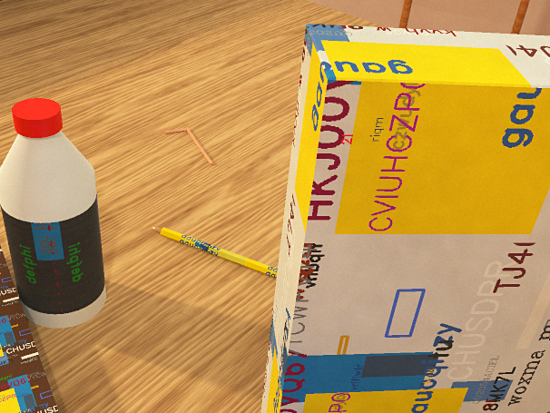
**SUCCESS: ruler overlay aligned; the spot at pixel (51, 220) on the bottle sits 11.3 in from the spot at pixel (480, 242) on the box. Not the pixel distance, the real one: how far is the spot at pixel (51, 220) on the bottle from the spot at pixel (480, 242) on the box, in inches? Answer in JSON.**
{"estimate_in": 11.3}

